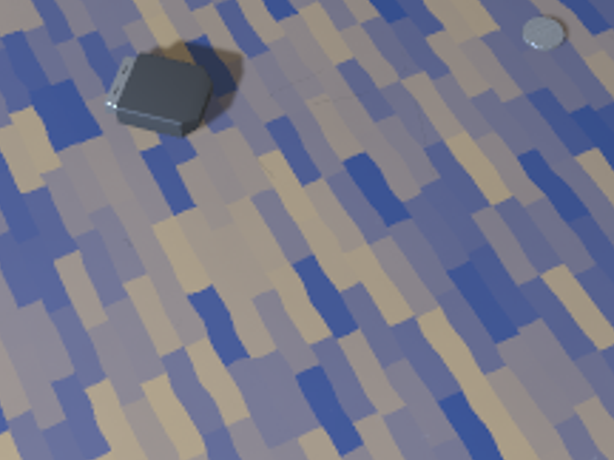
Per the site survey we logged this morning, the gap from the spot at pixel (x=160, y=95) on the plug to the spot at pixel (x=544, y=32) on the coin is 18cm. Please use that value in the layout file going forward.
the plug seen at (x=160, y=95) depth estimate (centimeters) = 48
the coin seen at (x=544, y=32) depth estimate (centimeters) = 53
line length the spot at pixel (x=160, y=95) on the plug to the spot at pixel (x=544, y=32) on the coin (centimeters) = 18
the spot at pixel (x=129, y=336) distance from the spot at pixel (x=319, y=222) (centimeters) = 10
